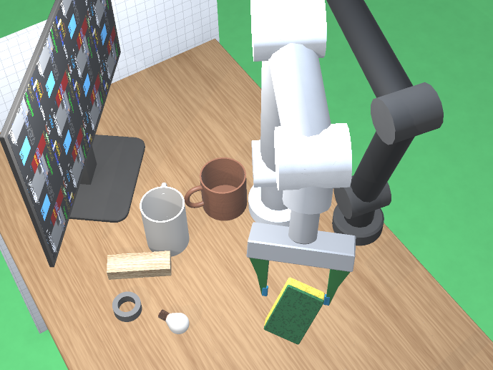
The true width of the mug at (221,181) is 0.1 m.
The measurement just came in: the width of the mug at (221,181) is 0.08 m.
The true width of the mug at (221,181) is 0.08 m.
